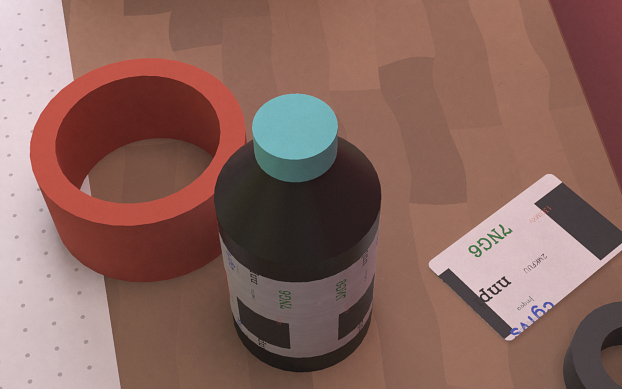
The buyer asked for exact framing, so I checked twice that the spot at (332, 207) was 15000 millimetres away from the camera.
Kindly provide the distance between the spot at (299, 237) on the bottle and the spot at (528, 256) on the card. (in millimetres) 155 millimetres
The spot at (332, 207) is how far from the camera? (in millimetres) It looks closer to 344 millimetres, so I'd double-check that 15000 millimetres.
